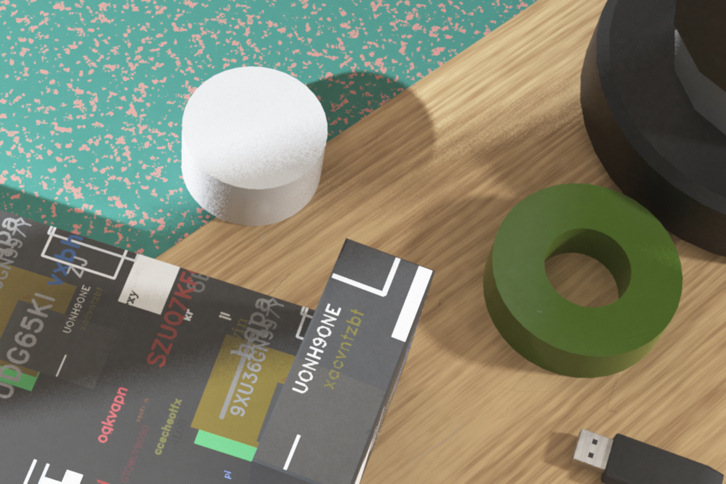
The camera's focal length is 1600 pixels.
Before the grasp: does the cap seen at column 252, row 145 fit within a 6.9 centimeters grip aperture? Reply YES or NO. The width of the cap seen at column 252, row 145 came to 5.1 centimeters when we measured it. YES.
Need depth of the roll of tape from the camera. The depth is 56.7 centimeters.
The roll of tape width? 6.9 centimeters wide.
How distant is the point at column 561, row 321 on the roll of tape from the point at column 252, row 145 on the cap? Straight line: 12.7 centimeters.
